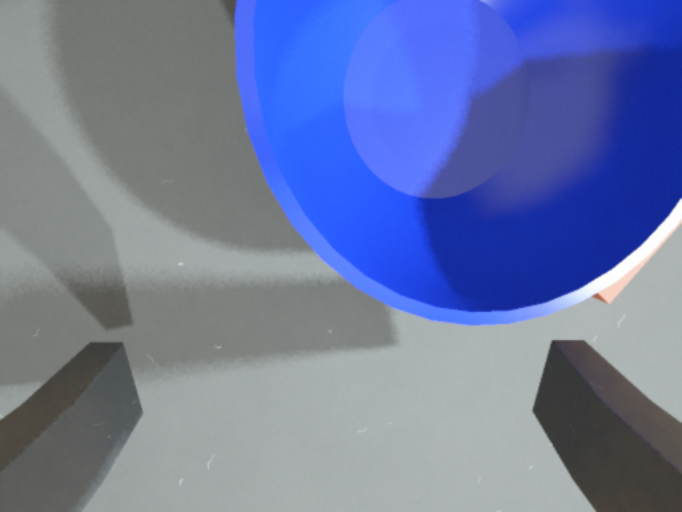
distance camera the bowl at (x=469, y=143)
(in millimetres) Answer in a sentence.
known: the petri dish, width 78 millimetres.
The bowl at (x=469, y=143) is at a depth of 113 millimetres.
